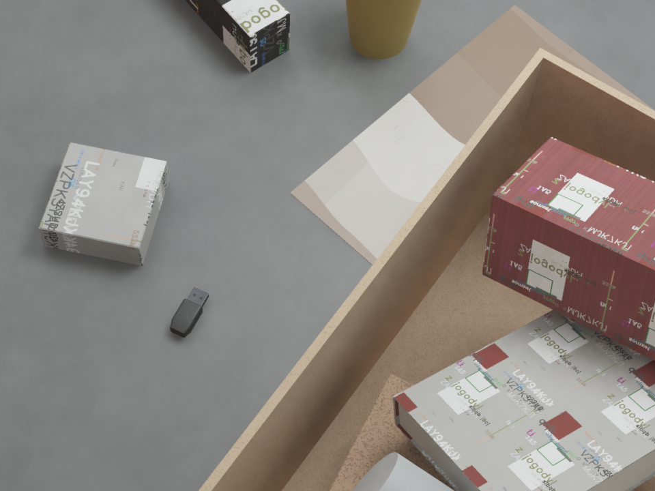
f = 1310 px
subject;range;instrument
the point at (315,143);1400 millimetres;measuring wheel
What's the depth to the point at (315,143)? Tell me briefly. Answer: 1400 millimetres.
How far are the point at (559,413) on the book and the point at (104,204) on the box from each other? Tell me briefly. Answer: 514 millimetres
